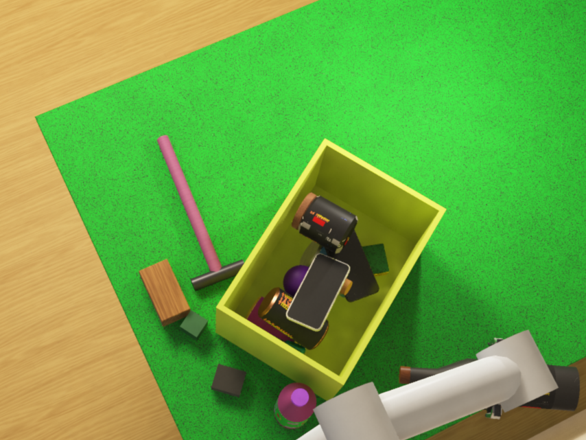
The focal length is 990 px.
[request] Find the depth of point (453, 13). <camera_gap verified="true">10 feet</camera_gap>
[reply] 10 feet
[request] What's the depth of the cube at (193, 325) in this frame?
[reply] approx. 9 feet
